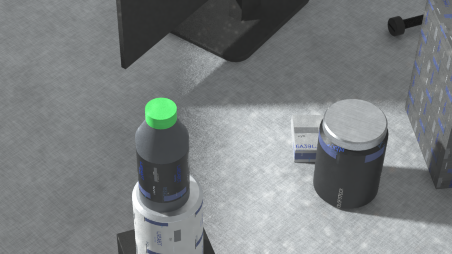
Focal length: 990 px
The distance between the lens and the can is 1013 millimeters.
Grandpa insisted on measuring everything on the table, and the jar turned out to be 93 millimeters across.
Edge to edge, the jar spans 93 millimeters.
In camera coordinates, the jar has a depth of 1336 millimeters.
